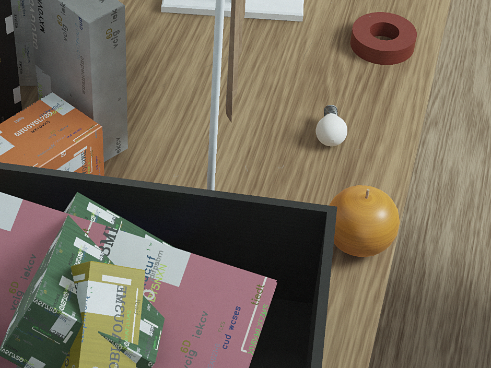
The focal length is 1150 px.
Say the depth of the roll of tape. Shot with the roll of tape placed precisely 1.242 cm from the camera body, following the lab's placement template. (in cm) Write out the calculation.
1.242 cm can't be right, so I'll go by the picture.
Actual span ≈ 6.8 cm
Edges: (352, 33), (414, 43)
Apparent span = √((414 - 352)² + (43 - 33)²) = 63 px
Depth = focal length · actual span / apparent span = 1150 · 6.8 / 63 = 124.1 cm
